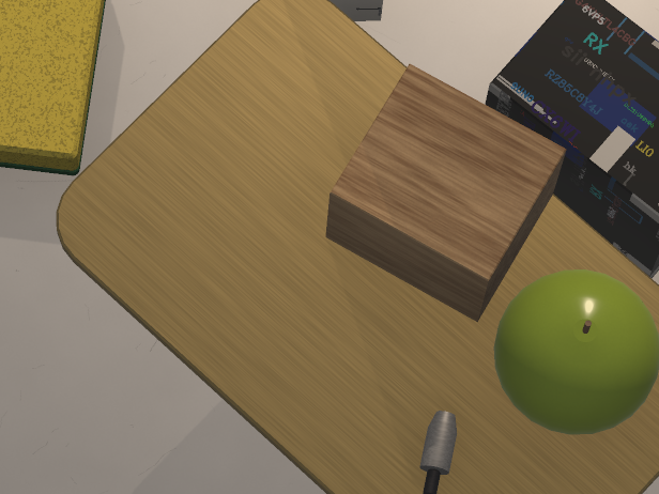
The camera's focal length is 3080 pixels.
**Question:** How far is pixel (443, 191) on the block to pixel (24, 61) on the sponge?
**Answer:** 0.23 metres.

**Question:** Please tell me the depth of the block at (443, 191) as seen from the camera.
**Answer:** 1.22 metres.

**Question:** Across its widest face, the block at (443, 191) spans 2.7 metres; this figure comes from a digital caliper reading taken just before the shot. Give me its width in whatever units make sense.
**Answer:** It looks closer to 0.08 metres, so I'd double-check that 2.7 metres.

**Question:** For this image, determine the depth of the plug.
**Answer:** 1.23 metres.

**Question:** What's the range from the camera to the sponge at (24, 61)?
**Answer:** 1.36 metres.

